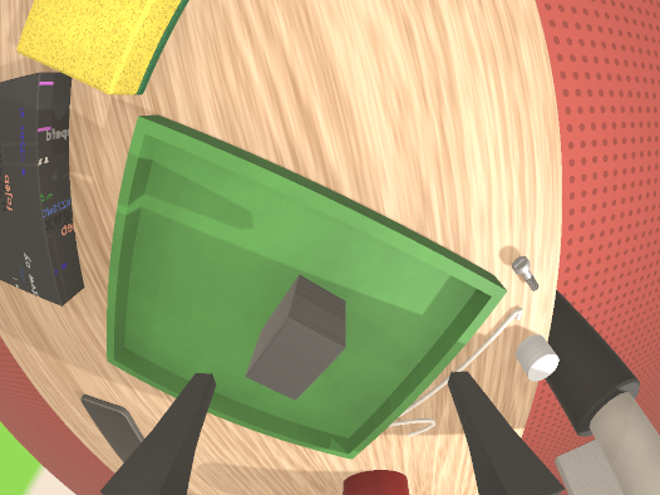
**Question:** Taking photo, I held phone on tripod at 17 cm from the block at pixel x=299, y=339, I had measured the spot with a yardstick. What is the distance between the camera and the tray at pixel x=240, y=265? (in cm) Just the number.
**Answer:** 21.2

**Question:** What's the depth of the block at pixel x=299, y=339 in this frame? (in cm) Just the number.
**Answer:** 17

